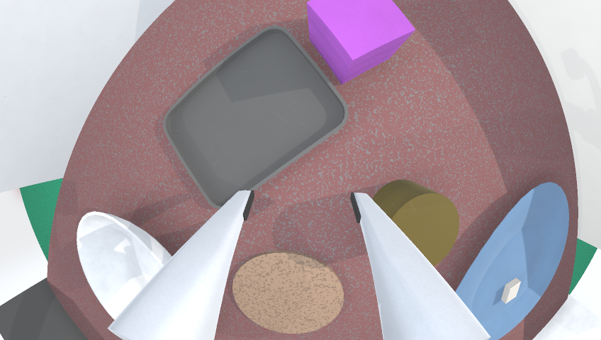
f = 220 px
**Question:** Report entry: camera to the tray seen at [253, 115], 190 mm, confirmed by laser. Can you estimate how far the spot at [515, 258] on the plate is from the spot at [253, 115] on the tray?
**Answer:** approximately 404 mm

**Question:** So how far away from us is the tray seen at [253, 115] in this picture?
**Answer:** 190 mm

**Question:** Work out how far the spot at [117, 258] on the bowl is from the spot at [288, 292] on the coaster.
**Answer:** approximately 260 mm

